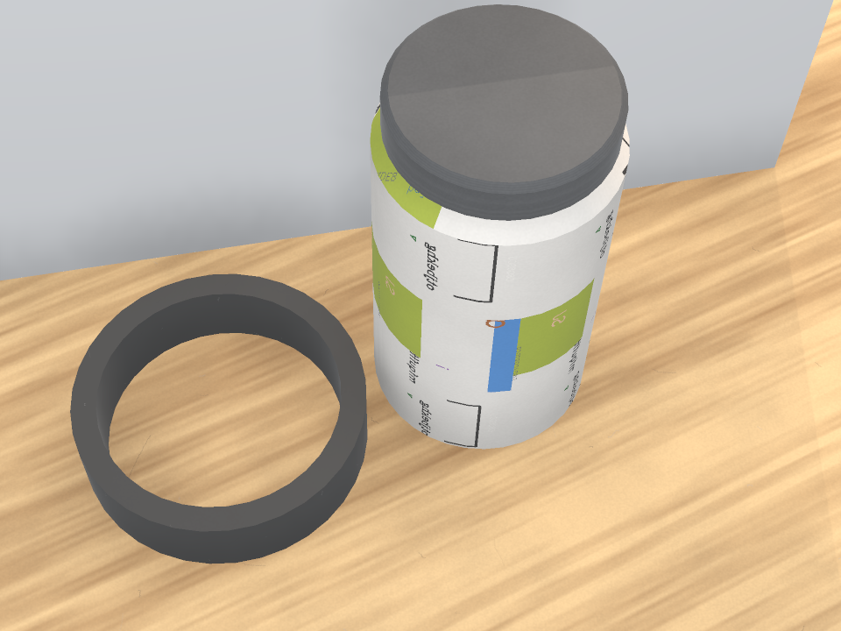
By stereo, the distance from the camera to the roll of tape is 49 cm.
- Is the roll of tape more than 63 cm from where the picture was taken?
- no
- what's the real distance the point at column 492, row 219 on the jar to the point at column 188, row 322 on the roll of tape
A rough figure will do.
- 15 cm
